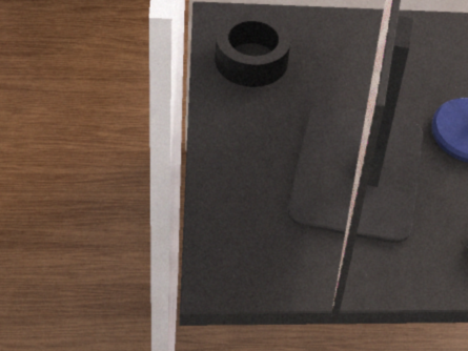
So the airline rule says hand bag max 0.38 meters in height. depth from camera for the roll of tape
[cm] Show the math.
Physical size ≈ 10.8 cm
Opposite edges: (215, 48), (289, 52)
Size in the image = √((289 − 215)² + (52 − 48)²) = 74 px
Focal length ≈ 1050 px
Depth = focal length × physical size / size in the image = 1050 × 10.8 / 74 = 153.2 cm
